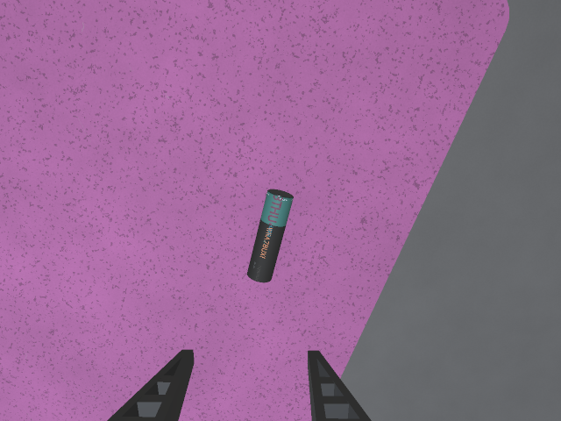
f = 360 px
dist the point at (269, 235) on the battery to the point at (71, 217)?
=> about 11.2 cm
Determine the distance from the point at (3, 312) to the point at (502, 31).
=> about 31.6 cm
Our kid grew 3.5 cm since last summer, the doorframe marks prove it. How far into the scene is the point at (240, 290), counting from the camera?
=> about 21.7 cm
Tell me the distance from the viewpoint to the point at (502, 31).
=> about 17.6 cm
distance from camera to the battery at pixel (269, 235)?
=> about 19.1 cm
